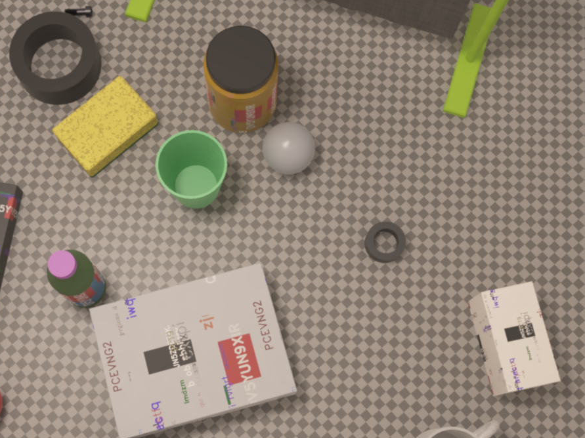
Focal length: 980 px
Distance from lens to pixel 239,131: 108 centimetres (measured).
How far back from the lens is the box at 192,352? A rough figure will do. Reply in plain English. 98 centimetres from the camera.
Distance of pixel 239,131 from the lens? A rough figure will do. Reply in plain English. The depth is 108 centimetres.
